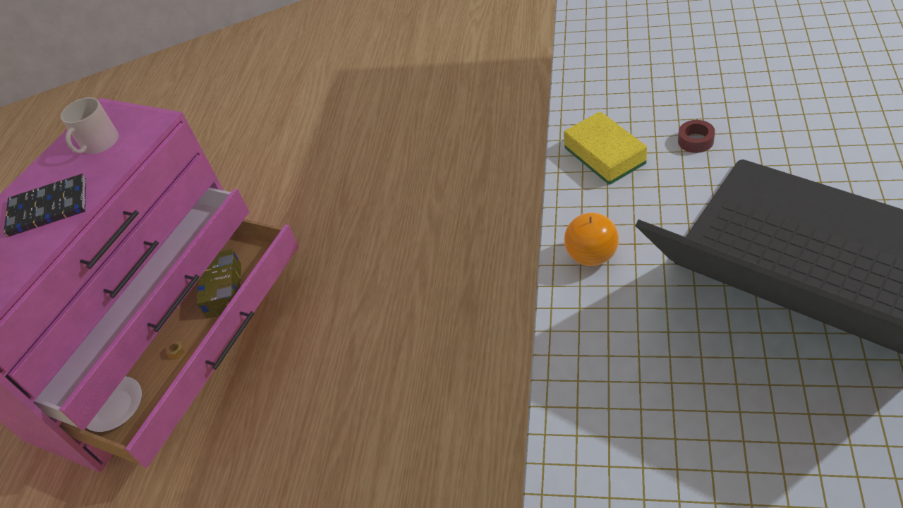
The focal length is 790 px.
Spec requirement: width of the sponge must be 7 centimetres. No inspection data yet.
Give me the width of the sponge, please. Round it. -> 8 centimetres.
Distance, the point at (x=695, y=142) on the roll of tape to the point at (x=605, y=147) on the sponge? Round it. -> 13 centimetres.
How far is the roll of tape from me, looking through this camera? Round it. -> 111 centimetres.
